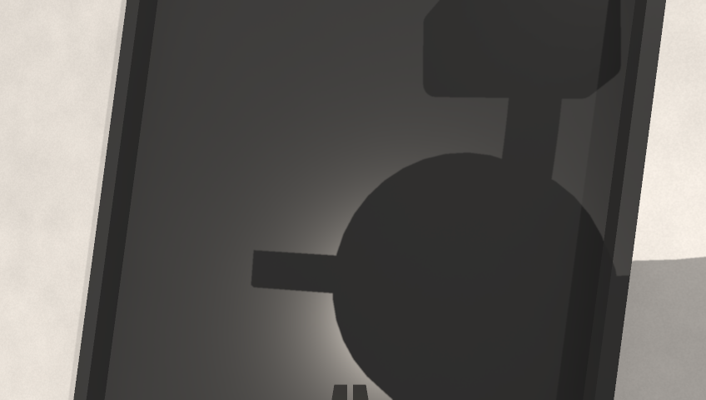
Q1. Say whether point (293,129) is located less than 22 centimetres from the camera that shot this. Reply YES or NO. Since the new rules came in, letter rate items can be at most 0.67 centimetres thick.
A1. YES

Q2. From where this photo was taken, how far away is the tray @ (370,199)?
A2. 18 centimetres

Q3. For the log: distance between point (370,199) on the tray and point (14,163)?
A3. 16 centimetres

